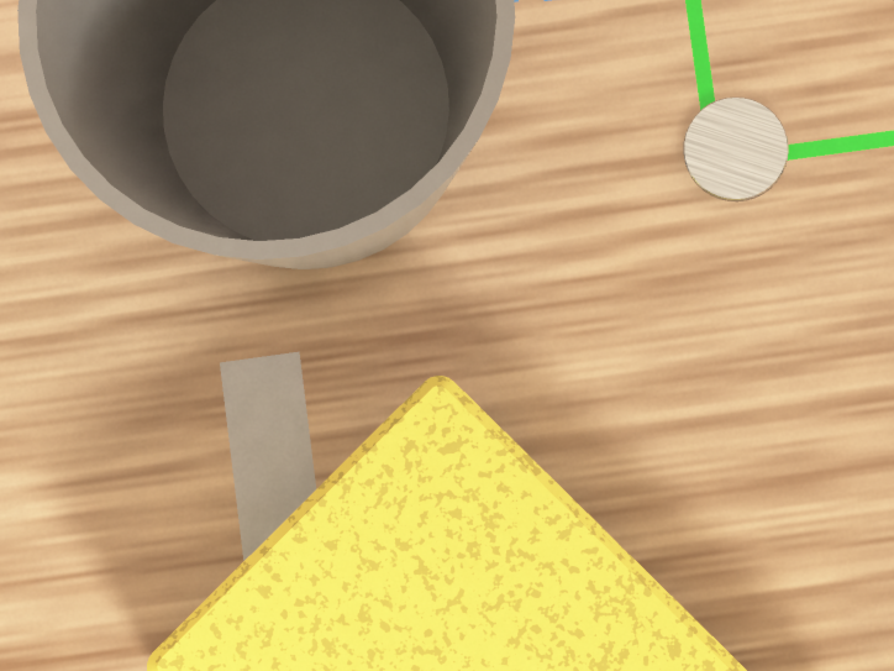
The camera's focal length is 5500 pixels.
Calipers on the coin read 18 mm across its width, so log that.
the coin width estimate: 18 mm
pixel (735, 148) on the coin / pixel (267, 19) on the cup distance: 85 mm
